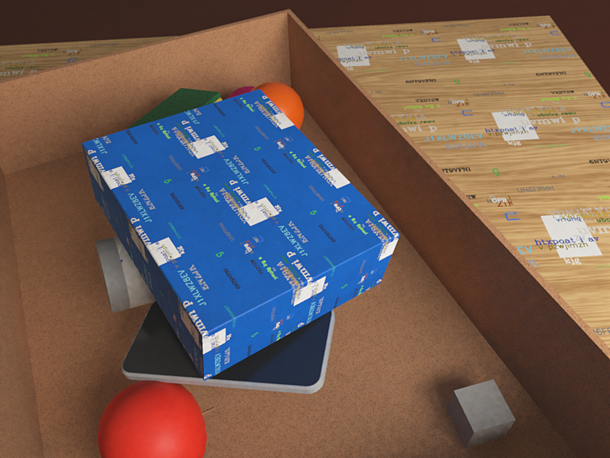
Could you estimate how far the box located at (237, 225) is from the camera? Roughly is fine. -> 39 centimeters from the camera.
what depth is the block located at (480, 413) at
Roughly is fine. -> The block located at (480, 413) sits about 42 centimeters away.
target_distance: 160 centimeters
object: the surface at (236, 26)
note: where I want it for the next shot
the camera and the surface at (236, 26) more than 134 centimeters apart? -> no
